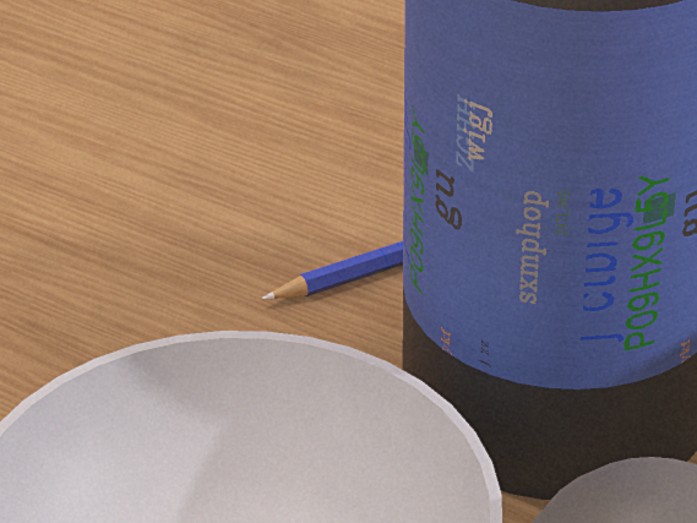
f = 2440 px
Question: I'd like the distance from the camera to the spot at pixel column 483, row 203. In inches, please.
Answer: 23.7 inches.

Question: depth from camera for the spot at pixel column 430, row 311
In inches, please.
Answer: 25.2 inches.

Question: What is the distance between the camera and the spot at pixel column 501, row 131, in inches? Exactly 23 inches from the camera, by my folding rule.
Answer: 23 inches.

